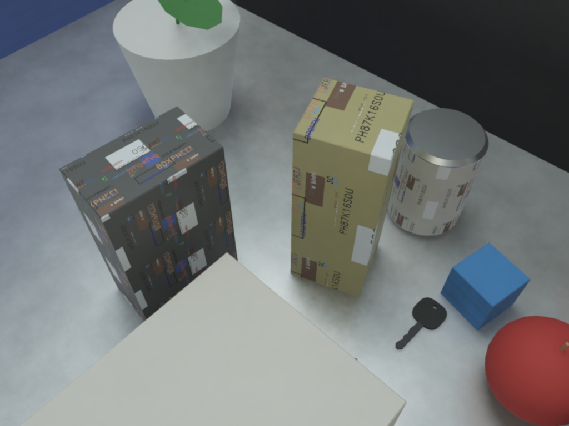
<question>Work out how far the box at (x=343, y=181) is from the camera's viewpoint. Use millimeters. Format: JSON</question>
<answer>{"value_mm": 383}</answer>
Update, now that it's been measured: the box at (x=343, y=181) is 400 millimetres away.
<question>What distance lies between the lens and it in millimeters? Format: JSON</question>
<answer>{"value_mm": 400}</answer>
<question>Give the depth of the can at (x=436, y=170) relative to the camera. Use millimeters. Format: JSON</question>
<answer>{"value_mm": 482}</answer>
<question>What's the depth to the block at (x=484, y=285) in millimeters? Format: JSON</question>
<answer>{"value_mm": 472}</answer>
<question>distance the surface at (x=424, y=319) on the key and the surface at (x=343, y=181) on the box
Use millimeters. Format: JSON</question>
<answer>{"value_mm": 182}</answer>
